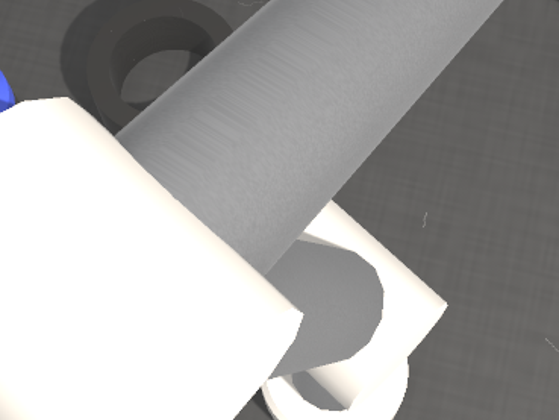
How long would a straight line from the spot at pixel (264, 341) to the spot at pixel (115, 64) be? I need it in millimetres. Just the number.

540

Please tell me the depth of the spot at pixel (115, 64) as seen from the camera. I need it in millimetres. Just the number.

766

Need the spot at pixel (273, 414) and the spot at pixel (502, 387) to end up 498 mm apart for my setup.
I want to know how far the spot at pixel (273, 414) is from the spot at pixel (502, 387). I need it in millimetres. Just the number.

154

